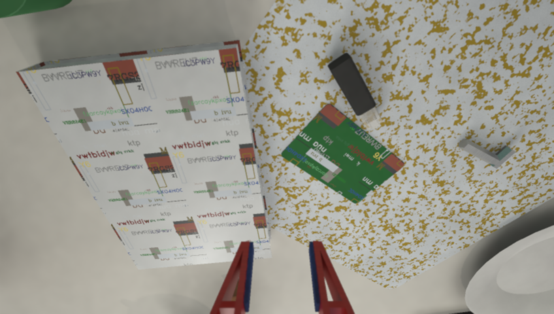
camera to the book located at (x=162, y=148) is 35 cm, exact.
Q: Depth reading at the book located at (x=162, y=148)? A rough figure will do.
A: 35 cm
